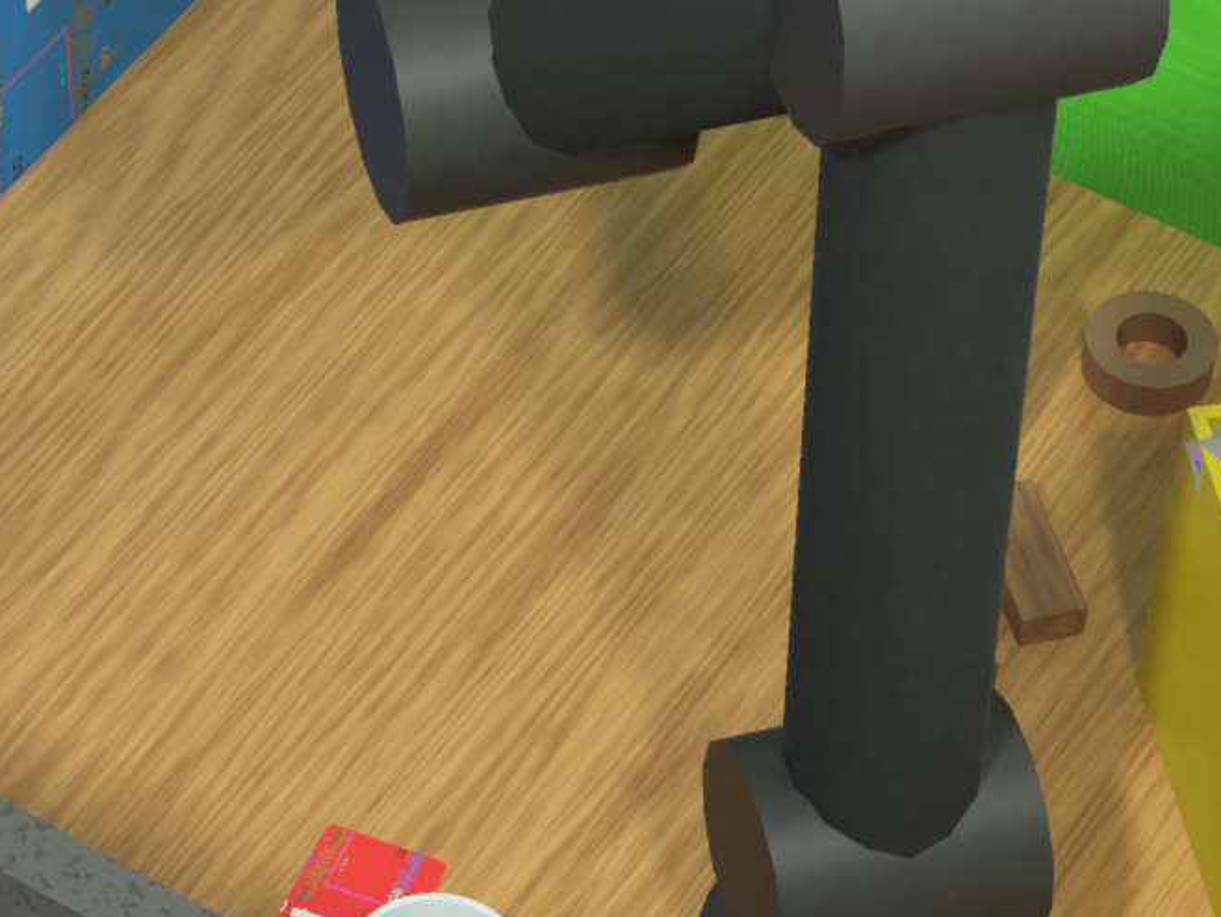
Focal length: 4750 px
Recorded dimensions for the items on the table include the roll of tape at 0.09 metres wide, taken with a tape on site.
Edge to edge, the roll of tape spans 0.09 metres.
